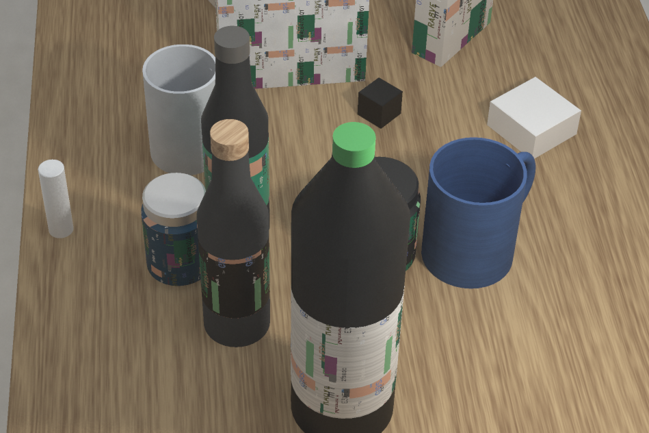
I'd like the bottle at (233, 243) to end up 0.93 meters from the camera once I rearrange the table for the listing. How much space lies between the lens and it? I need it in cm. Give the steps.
Physical size ≈ 5.8 cm
Endpoints: (197, 234), (268, 232)
Size in the image = √((268 - 197)² + (234 - 232)²) = 71 px
Focal length ≈ 1400 px
Distance from the camera = focal length · physical size / size in the image = 1400 · 5.8 / 71 = 114.4 cm
